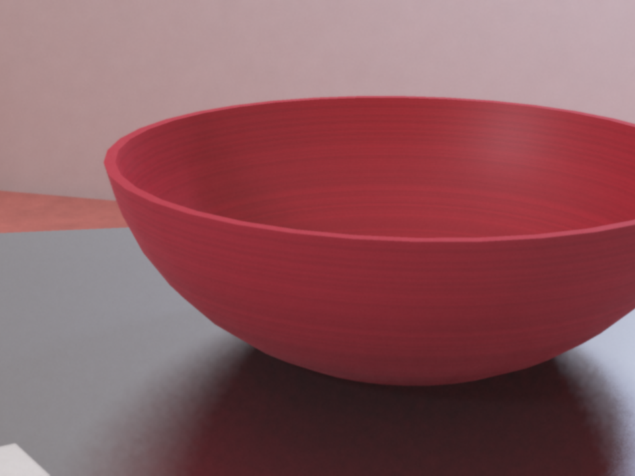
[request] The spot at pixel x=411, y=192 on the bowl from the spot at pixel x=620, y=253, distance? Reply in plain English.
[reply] The segment joining the spot at pixel x=411, y=192 on the bowl and the spot at pixel x=620, y=253 has a length of 136 mm.
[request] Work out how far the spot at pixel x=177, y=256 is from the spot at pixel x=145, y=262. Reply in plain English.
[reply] A string stretched from the spot at pixel x=177, y=256 to the spot at pixel x=145, y=262 would measure 124 mm.
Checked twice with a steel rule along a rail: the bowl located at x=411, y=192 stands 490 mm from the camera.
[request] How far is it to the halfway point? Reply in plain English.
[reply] It works out to 245 mm.
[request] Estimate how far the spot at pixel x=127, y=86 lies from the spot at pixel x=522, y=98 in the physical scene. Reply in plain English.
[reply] The 3D distance between the spot at pixel x=522, y=98 and the spot at pixel x=127, y=86 comes to 856 mm.
